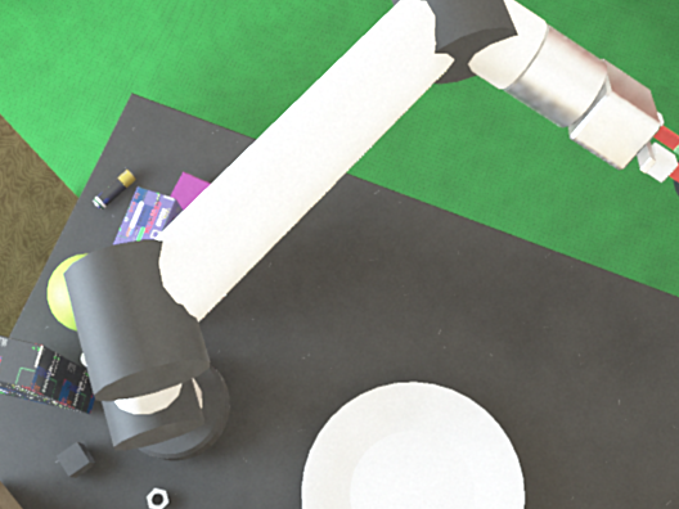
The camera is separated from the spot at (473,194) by 1950 millimetres.
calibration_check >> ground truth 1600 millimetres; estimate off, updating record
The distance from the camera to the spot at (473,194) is 1600 millimetres.
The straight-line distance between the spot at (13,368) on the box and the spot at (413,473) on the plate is 325 millimetres.
